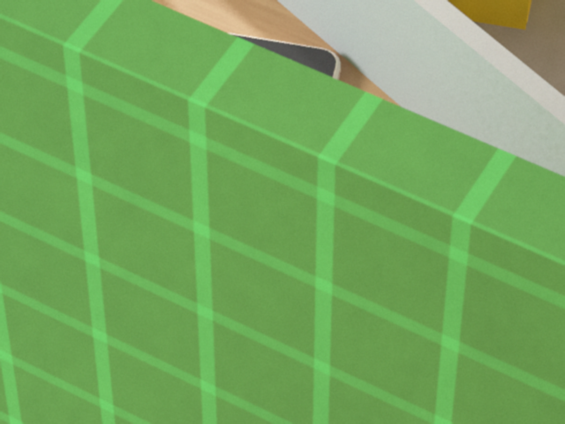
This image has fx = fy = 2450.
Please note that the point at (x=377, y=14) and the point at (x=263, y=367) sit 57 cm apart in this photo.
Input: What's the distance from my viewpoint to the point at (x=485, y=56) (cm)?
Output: 106.2 cm
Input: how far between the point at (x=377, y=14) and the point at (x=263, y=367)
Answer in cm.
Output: 57 cm
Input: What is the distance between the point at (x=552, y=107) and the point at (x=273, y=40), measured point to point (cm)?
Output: 17 cm
